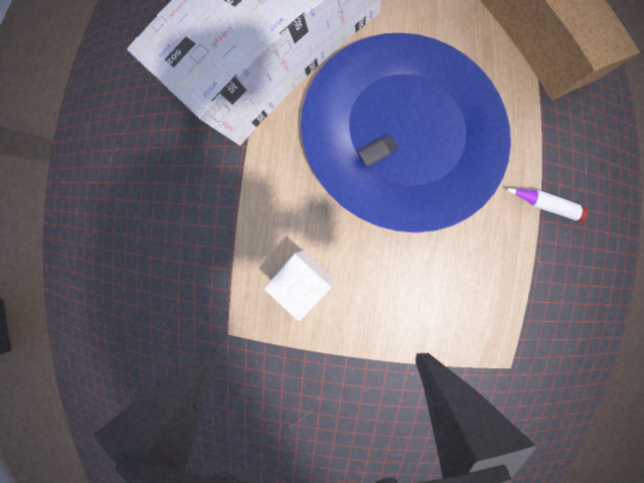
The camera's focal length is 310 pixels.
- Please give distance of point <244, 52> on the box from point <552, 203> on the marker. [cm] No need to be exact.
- 29 cm
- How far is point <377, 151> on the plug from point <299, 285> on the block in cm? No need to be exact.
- 13 cm
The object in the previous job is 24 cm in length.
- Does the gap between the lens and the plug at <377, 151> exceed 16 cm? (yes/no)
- Yes
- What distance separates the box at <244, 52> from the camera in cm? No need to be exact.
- 19 cm
